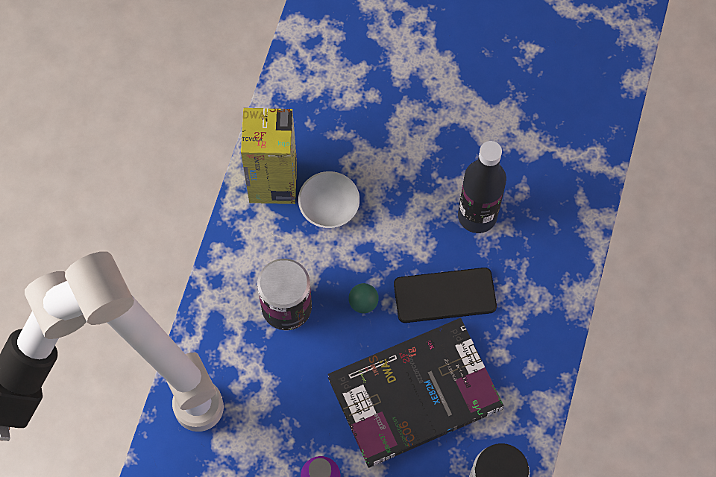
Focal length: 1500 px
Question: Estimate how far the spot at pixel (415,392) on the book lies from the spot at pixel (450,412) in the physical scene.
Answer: 0.06 m

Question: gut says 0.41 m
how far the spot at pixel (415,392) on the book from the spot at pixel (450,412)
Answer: 0.06 m

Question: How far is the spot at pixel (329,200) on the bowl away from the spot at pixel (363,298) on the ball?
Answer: 0.18 m

